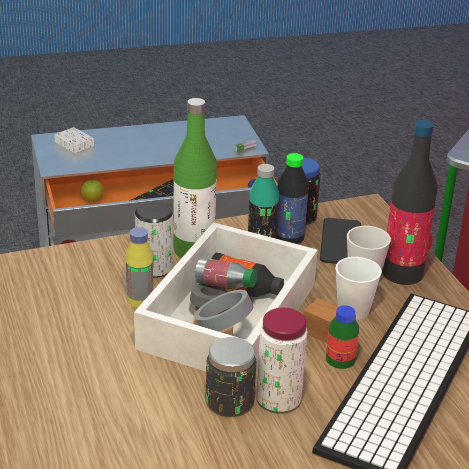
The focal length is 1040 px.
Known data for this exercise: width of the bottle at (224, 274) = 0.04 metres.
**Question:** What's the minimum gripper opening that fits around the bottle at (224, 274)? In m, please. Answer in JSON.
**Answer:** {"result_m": 0.04}

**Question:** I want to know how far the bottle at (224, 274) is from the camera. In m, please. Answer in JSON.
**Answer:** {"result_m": 1.58}

